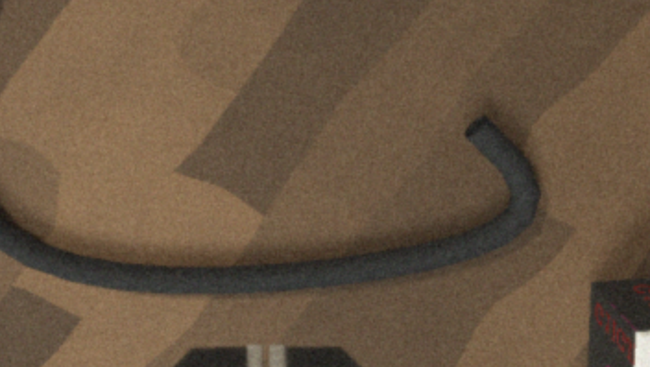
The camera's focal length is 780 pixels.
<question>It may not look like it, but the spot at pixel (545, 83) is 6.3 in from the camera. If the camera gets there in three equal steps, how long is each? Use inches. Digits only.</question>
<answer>2.1</answer>
